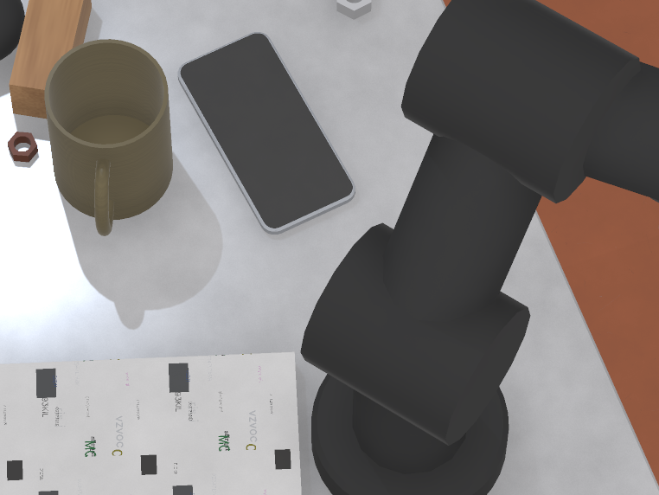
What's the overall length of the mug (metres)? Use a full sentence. The span of the mug along its longest direction is 0.14 meters.
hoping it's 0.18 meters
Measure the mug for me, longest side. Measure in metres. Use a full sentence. The true length of the mug, not its pixel size, is 0.14 meters.
